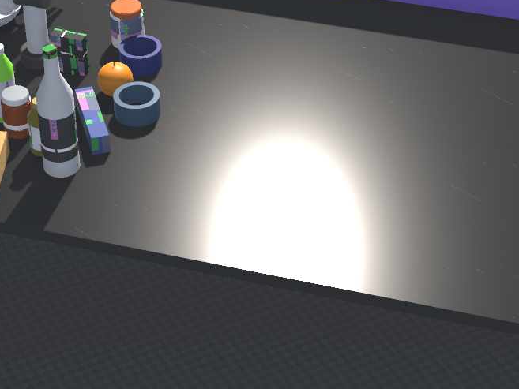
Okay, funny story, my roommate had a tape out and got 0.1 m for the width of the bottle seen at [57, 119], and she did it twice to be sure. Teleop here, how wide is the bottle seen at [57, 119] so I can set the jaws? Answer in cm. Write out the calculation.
Real span ~ 10.0 cm (your figure)
There's nothing to calculate: the width is 10.0 cm.
